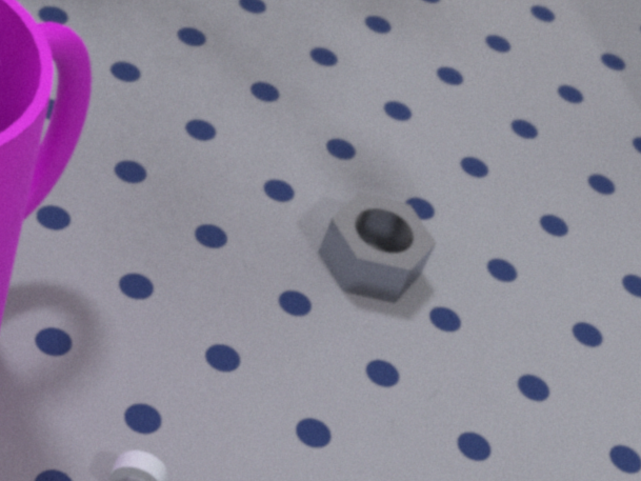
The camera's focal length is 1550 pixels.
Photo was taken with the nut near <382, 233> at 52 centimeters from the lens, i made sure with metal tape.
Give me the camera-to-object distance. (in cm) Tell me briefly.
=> It's 52 cm.
